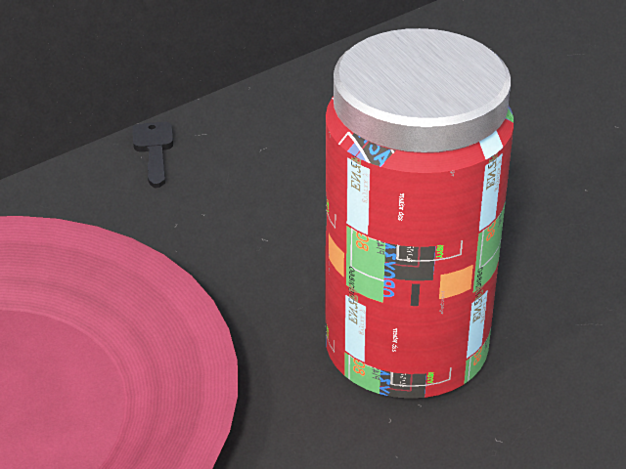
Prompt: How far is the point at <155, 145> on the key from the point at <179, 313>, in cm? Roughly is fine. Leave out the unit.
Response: 14

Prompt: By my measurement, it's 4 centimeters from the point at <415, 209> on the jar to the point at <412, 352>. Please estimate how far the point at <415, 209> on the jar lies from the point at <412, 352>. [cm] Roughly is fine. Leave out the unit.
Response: 4

